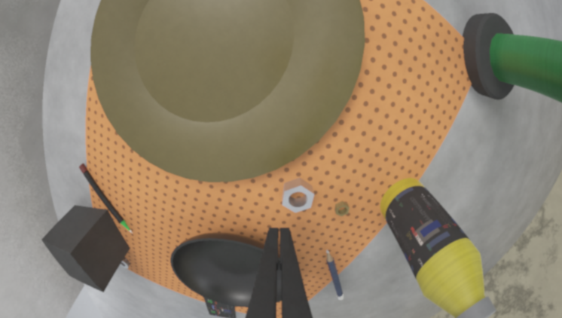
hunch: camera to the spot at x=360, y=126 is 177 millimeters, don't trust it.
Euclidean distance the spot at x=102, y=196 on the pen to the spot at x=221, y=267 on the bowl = 176 millimeters
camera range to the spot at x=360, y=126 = 167 millimeters
